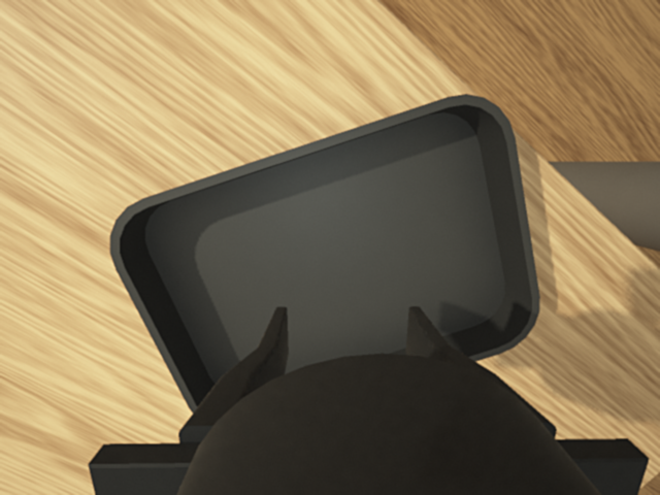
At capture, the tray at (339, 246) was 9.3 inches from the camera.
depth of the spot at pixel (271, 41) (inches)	8
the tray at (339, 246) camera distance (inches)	9.3
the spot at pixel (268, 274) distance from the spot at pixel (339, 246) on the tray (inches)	2.2
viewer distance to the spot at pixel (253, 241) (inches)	9.1
